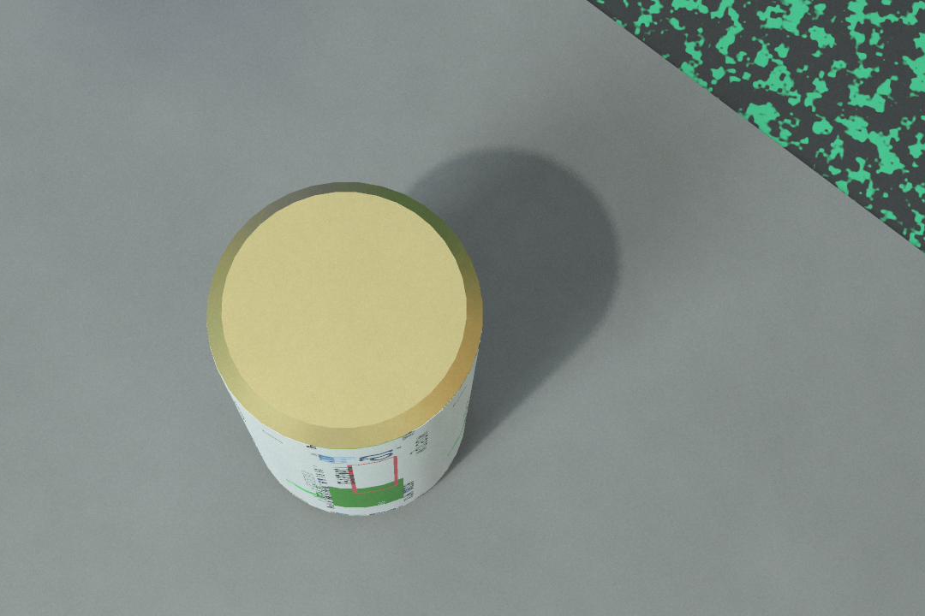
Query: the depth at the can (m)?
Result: approximately 0.373 metres
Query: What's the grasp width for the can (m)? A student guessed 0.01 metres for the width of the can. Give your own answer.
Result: approximately 0.064 metres
